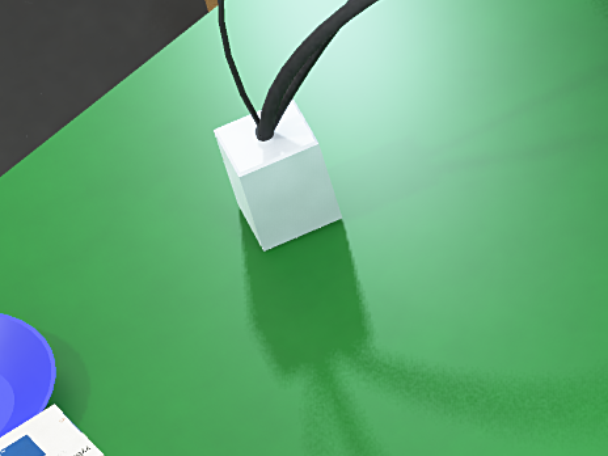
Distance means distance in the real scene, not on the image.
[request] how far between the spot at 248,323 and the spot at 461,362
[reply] about 17 centimetres
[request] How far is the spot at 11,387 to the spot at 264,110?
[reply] about 26 centimetres
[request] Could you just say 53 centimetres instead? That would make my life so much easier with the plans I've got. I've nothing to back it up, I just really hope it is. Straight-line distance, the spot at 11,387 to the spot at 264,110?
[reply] about 26 centimetres
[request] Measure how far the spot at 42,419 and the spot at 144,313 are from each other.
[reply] about 20 centimetres
